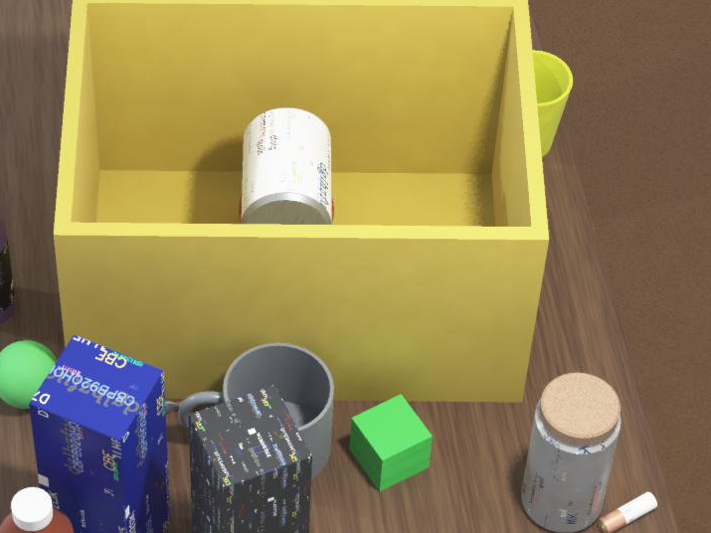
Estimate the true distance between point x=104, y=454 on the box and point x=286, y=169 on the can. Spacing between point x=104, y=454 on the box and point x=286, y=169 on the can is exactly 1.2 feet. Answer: 1.2 feet
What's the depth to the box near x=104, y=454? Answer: 6.4 feet
